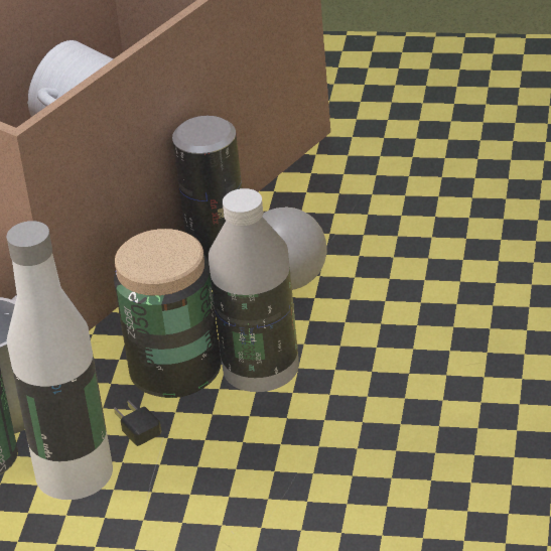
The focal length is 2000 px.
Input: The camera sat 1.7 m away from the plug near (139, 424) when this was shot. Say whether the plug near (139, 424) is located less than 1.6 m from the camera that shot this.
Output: No
